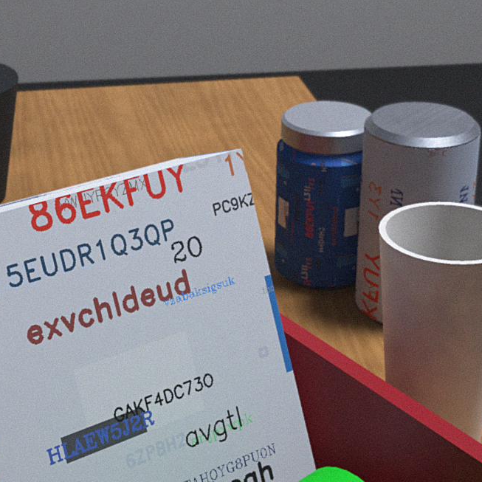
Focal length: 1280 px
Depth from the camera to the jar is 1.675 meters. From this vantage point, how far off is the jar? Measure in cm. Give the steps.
Depth ≈ 167.5 cm (from the question)
Answer: 167.5 cm
